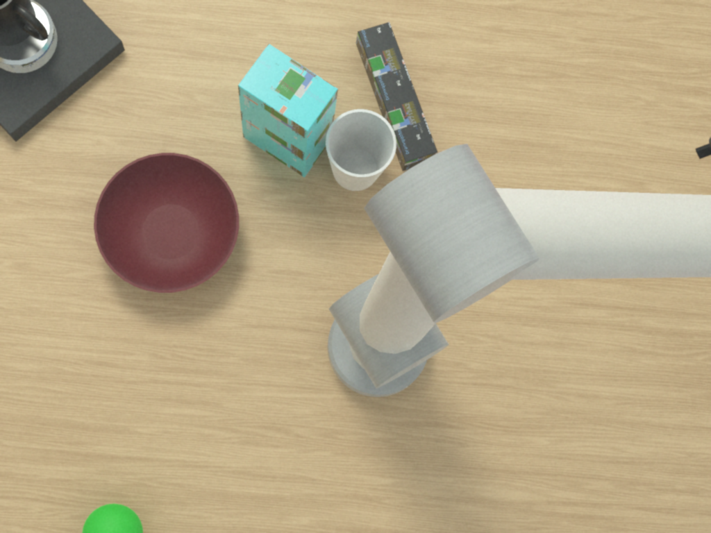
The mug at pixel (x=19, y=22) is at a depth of 137cm.
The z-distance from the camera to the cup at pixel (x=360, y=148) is 147cm.
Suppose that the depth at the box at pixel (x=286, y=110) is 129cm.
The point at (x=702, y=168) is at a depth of 150cm.
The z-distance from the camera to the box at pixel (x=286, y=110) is 129cm.
